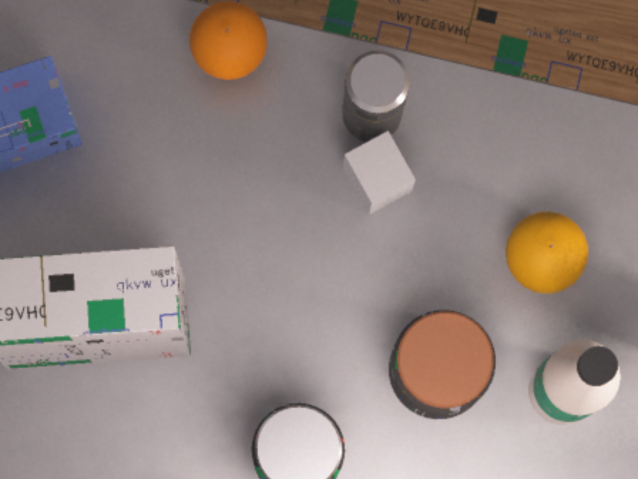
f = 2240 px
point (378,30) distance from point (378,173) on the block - 3 ft
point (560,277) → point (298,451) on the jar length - 1 ft
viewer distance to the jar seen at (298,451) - 6 ft
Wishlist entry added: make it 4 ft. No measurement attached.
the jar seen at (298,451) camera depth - 6 ft
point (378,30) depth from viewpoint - 9 ft
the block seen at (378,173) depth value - 6 ft
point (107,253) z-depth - 6 ft
